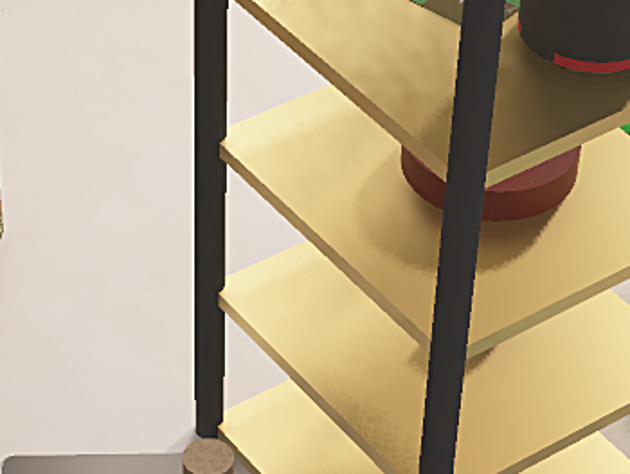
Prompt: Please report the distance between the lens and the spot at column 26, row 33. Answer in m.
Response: about 1.98m

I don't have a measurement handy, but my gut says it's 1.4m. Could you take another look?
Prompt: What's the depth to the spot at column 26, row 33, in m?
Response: about 1.98m

